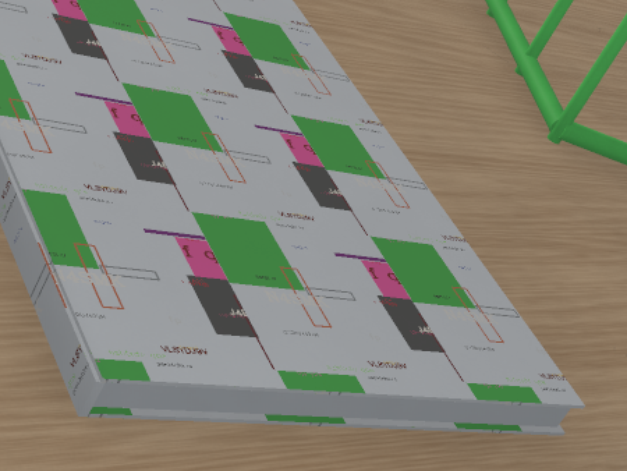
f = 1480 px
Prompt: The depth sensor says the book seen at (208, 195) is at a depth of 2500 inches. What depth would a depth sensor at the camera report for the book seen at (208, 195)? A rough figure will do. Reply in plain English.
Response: It looks closer to 14 inches, so I'd double-check that 2500 inches.

